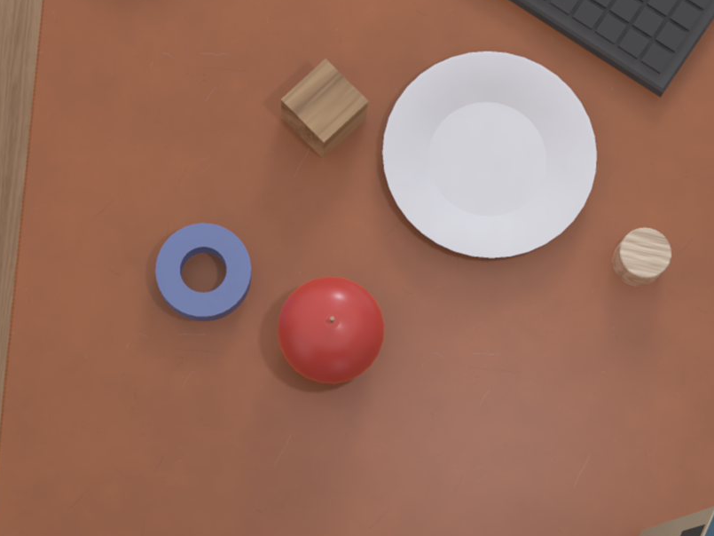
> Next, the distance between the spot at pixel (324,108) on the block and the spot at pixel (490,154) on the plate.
0.12 m.
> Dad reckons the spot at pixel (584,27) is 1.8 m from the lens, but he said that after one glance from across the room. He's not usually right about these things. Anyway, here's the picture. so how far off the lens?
1.26 m.
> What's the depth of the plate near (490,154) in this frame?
1.25 m.
